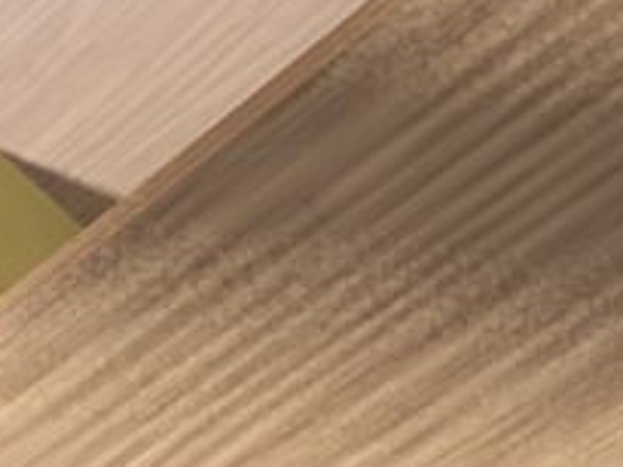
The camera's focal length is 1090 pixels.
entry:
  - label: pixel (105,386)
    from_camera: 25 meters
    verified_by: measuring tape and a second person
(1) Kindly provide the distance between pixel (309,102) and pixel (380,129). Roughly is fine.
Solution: 0.01 meters
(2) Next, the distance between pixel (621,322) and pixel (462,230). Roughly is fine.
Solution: 0.03 meters
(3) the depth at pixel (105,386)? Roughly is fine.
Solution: I think there's been a mix-up: it looks like 0.21 meters, not 25 meters.
